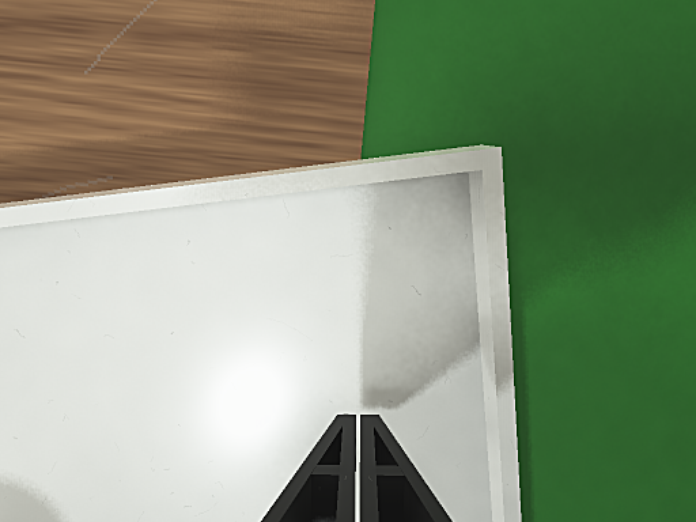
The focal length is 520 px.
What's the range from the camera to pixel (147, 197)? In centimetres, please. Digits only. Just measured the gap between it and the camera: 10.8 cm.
10.8
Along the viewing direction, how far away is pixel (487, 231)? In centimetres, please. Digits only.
10.7
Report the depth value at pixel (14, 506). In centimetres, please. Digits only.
14.6
